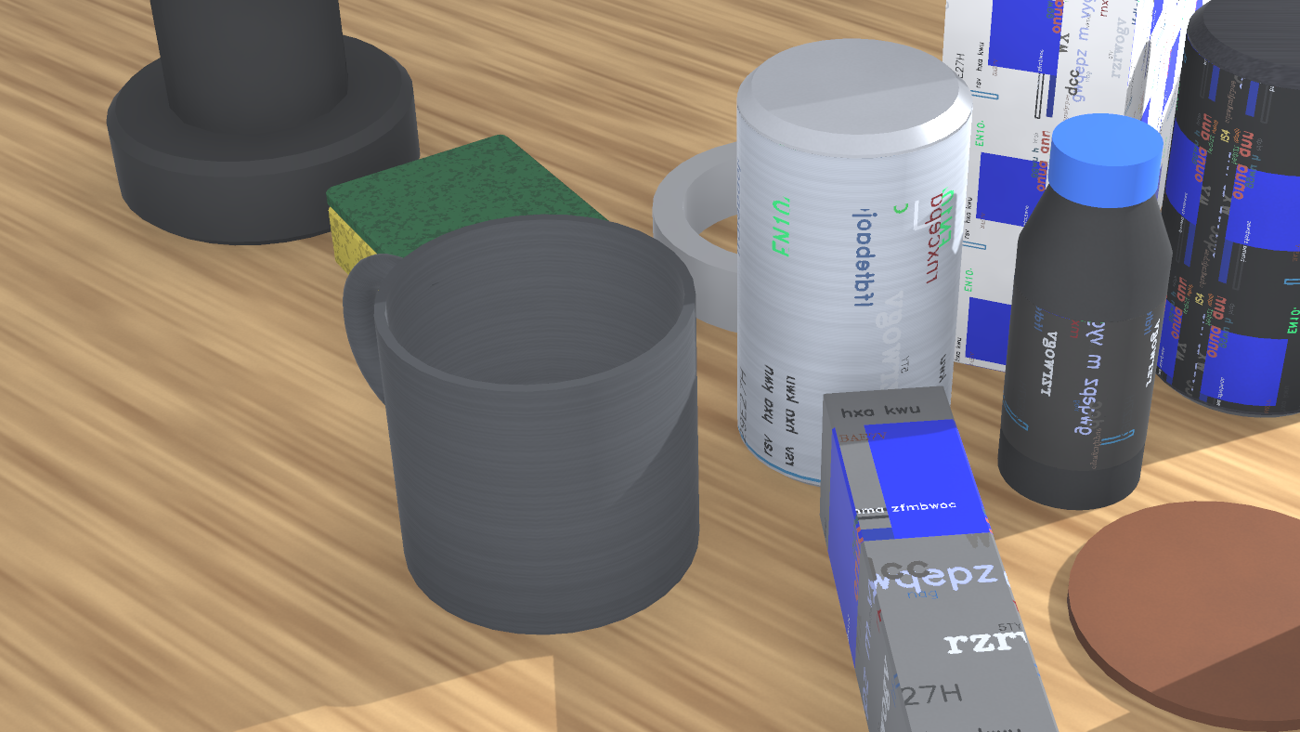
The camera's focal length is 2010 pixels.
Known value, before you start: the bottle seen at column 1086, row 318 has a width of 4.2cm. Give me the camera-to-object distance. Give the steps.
True span ~ 4.2 cm (from the question)
Edge pixels: (1012, 301), (1162, 321)
Span in the image = sqrt((1162 - 1012)**2 + (321 - 301)**2) = 151 px
Distance = focal length * true span / span in the image = 2010 * 4.2 / 151 = 55.9 cm
